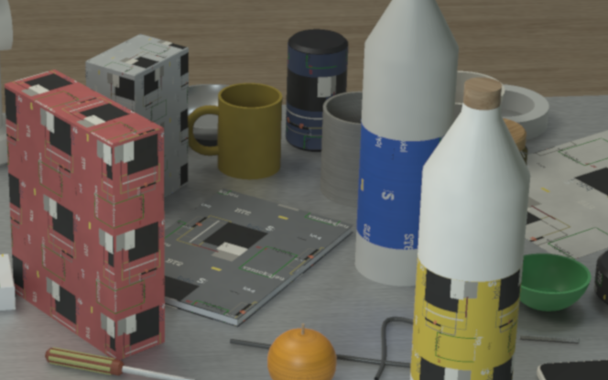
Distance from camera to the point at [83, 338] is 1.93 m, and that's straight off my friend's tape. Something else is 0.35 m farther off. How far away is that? 2.28 m
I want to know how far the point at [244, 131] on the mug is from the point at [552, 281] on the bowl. ~0.39 m
